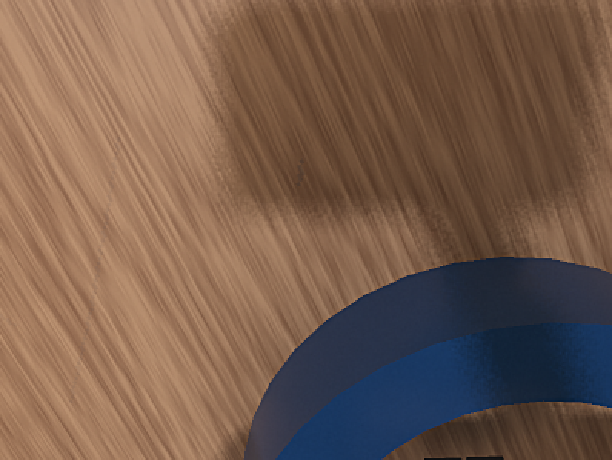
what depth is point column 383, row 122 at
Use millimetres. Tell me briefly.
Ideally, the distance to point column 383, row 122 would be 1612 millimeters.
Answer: Point column 383, row 122 has a depth from the camera of 126 millimeters.
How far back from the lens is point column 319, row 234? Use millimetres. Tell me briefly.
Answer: In camera coordinates, point column 319, row 234 has a depth of 135 millimeters.
